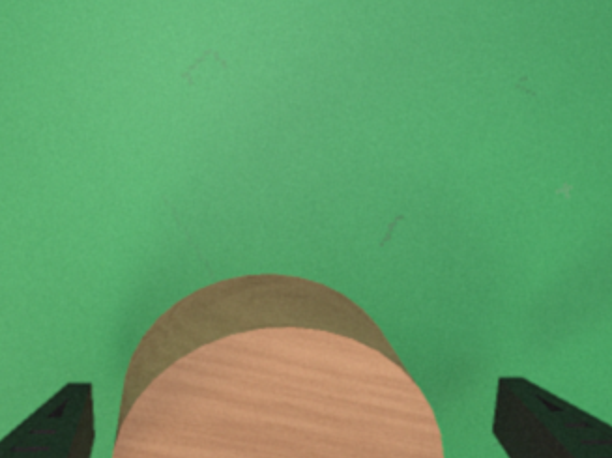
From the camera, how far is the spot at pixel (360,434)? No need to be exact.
4 inches.
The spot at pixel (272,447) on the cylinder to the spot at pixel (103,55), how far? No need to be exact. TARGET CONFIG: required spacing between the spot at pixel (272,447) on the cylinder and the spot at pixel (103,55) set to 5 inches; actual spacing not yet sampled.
3 inches.
